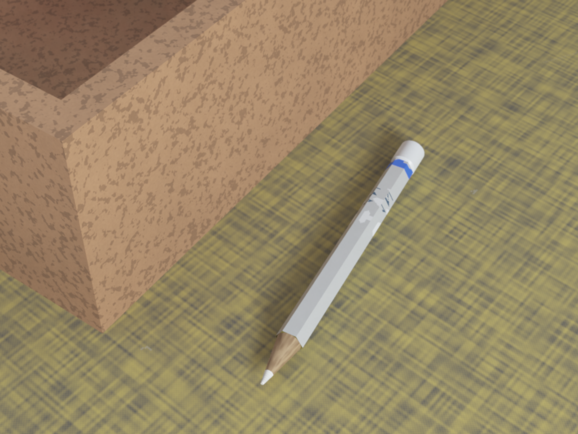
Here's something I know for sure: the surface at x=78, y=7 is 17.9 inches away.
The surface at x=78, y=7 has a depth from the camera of 17.9 inches.
